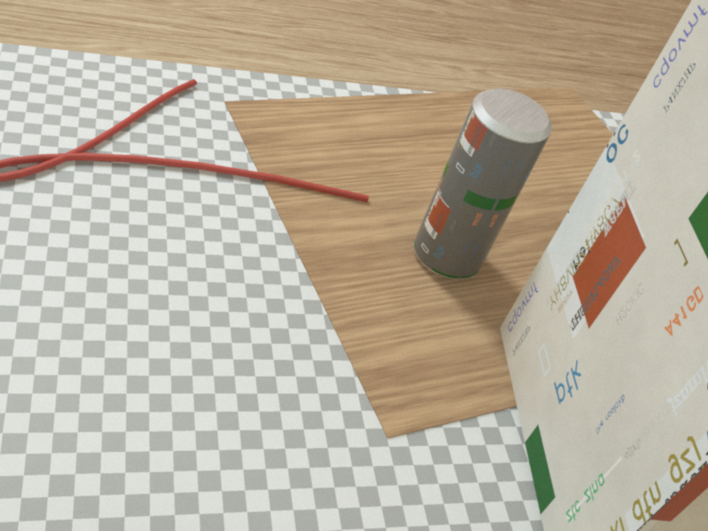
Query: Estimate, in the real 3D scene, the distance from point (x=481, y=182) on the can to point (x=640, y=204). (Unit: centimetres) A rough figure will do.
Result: 13
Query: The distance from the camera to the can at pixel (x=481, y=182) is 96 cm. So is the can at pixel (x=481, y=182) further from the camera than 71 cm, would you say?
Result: Yes.
